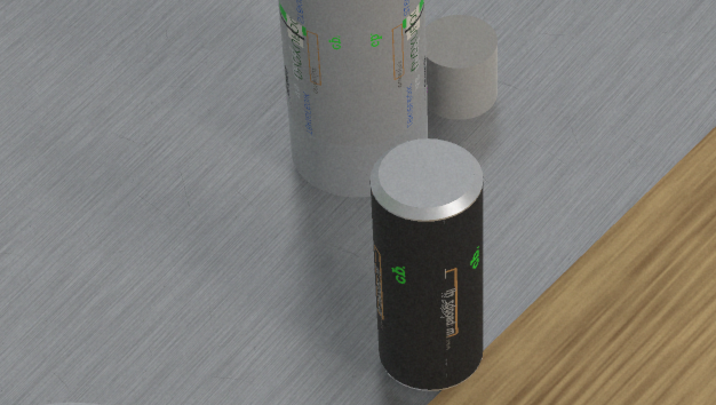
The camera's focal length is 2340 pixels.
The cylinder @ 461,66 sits 128.1 centimetres from the camera.
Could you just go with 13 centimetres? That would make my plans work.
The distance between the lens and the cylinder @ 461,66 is 128.1 centimetres.
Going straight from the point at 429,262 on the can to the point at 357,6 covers 14.8 centimetres.
